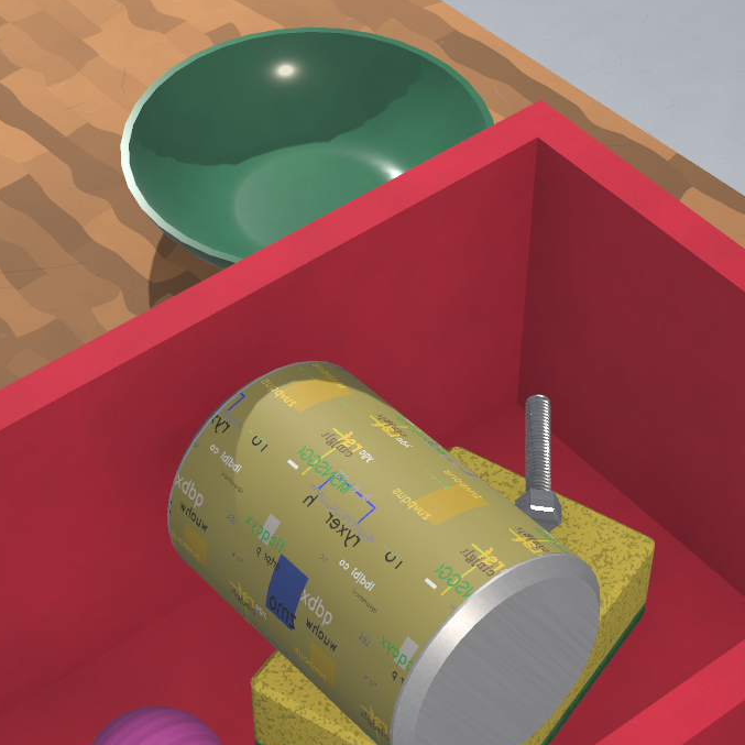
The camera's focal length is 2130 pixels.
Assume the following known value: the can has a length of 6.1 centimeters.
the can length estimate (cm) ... 6.1
